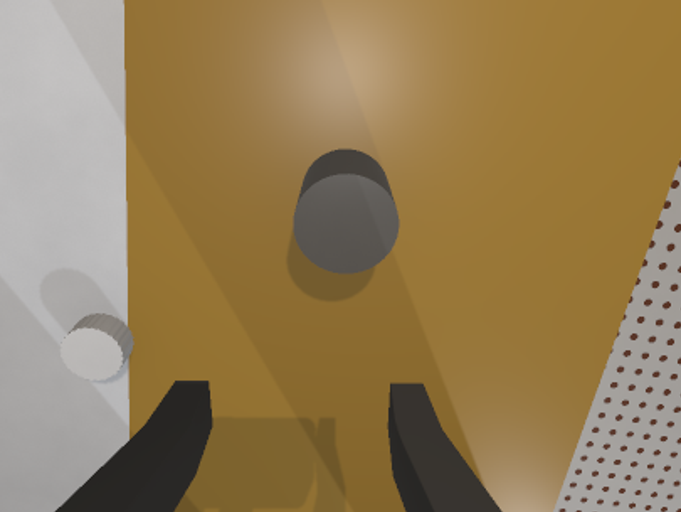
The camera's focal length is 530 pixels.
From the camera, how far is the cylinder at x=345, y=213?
roughly 22.6 cm
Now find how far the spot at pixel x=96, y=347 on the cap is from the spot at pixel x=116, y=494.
roughly 22 cm
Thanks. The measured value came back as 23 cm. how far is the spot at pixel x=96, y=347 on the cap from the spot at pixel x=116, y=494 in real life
23 cm
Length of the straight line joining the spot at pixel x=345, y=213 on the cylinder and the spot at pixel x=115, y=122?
roughly 13.6 cm
